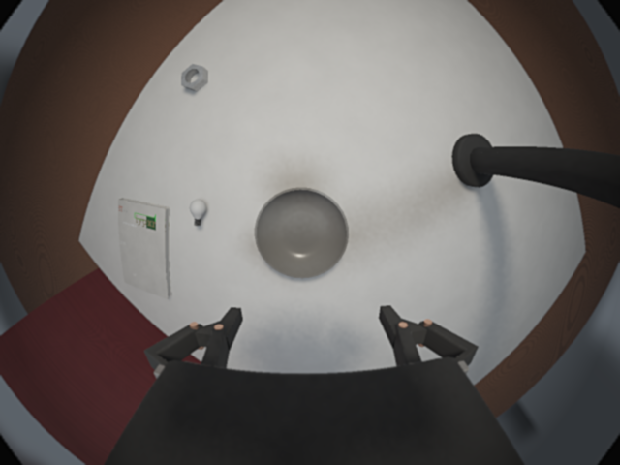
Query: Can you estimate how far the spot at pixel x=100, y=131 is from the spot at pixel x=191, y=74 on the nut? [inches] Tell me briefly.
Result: 53.8 inches or so.
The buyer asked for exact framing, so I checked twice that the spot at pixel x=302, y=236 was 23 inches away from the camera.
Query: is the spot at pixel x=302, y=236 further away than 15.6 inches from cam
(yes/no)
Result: Yes.
